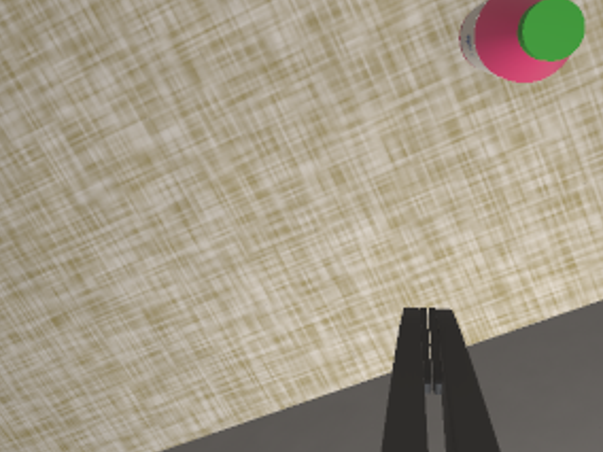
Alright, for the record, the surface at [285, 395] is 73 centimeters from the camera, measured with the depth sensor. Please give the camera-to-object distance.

73 centimeters

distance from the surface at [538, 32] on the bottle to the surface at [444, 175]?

30 centimeters

